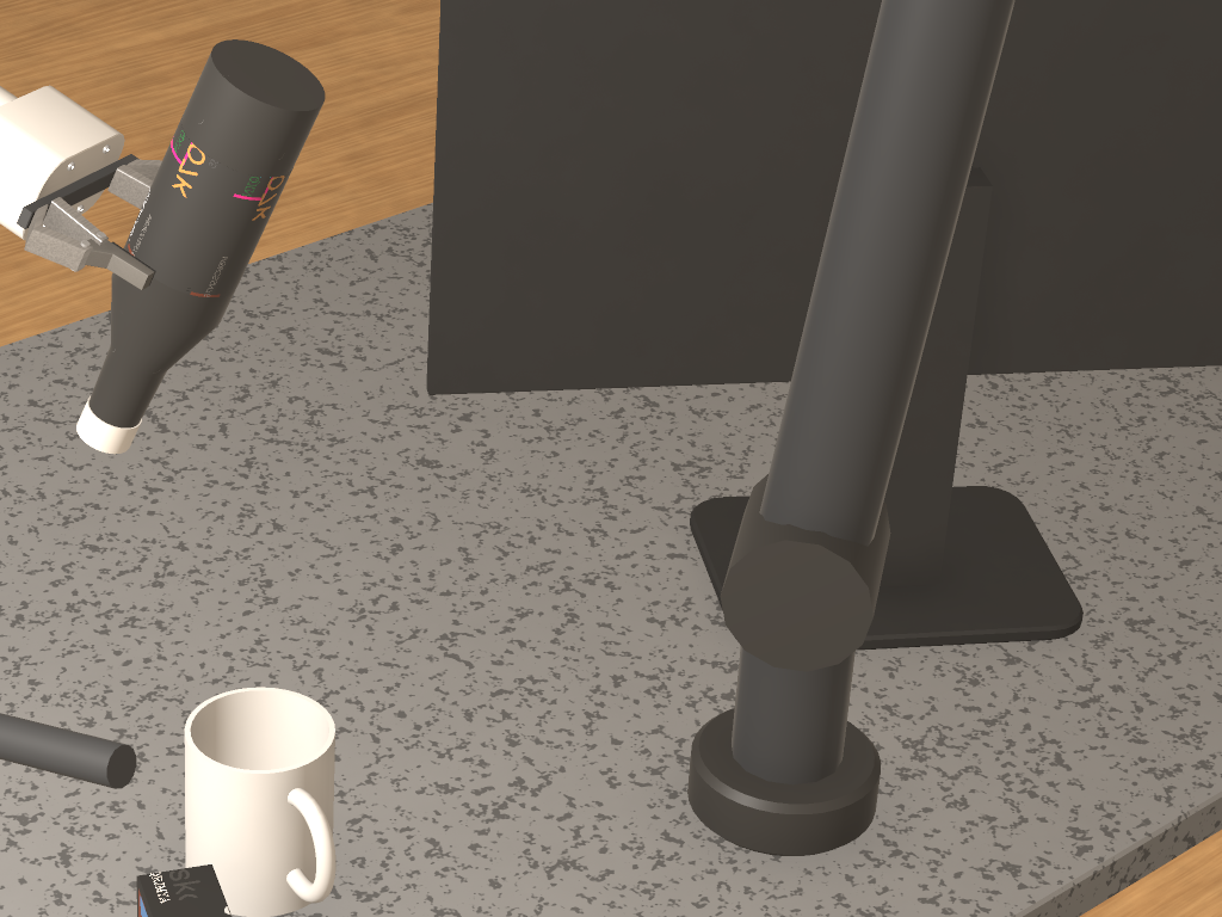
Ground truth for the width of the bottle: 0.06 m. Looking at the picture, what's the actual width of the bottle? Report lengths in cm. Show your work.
Real size = 6.0 cm (as stated)
Answer: 6.0 cm
